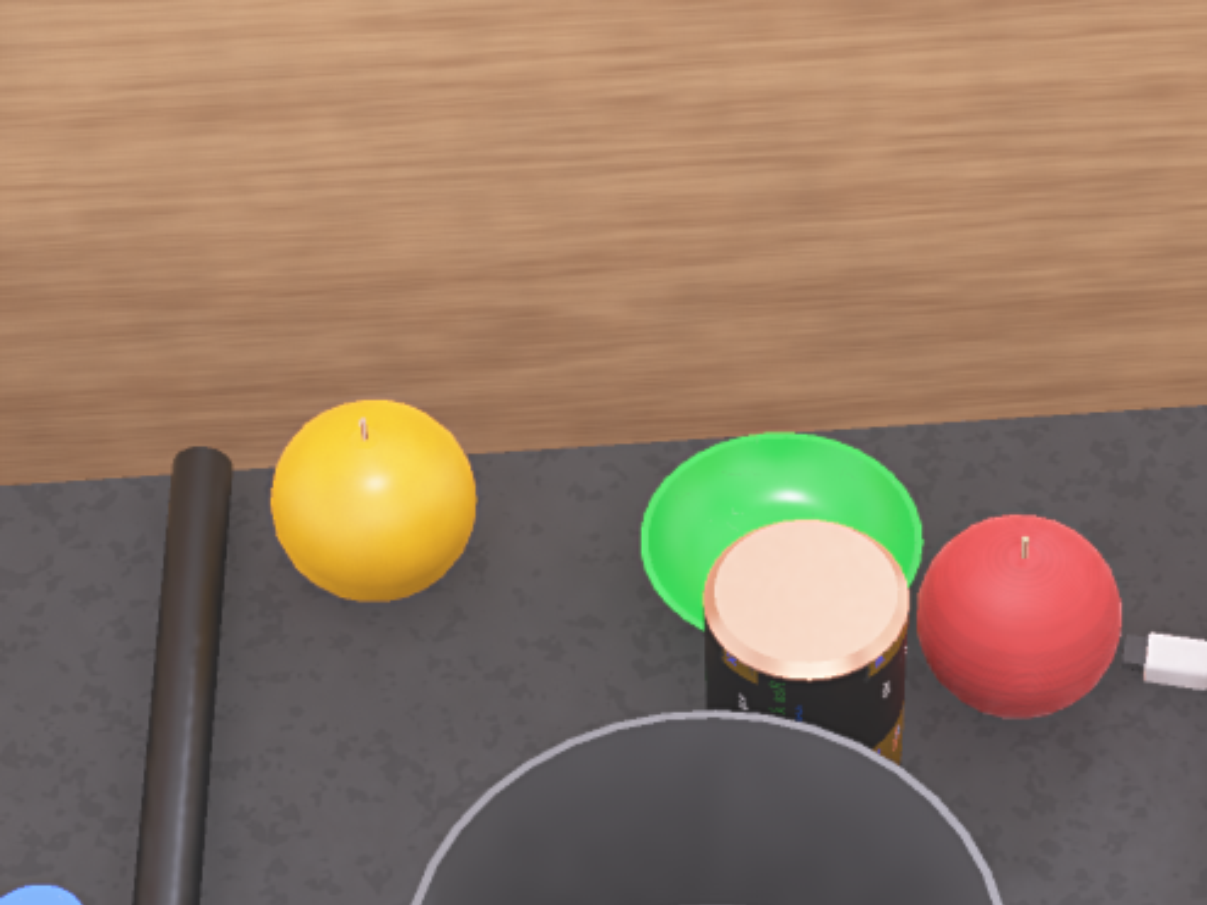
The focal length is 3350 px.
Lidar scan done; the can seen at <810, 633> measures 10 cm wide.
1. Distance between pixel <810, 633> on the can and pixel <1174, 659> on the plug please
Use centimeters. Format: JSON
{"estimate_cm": 25.8}
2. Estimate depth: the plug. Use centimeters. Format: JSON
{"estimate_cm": 183.1}
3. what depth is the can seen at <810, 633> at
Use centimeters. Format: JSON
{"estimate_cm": 166.8}
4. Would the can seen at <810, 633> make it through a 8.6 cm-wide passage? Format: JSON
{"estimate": false}
